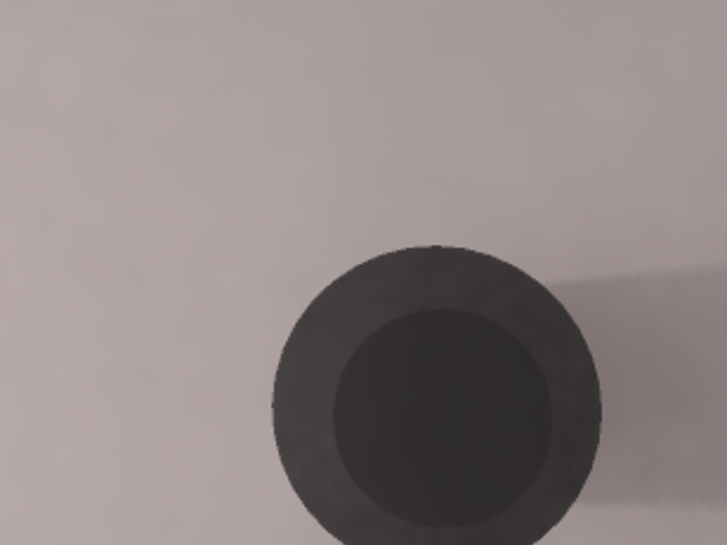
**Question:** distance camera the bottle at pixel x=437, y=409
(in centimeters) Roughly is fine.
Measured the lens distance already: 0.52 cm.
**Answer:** About 17 cm, going by the photo. Is 0.52 cm a typo?

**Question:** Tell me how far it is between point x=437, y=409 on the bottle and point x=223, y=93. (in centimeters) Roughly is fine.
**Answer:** 22 cm.

